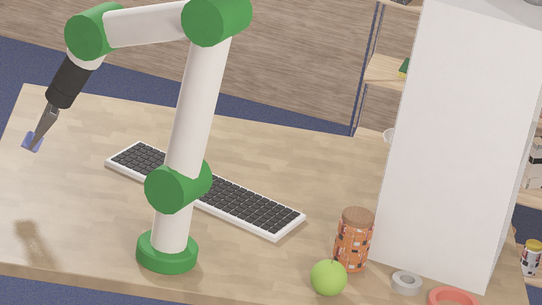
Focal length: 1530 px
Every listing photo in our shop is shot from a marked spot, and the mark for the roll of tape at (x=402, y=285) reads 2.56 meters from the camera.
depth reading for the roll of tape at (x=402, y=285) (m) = 2.56
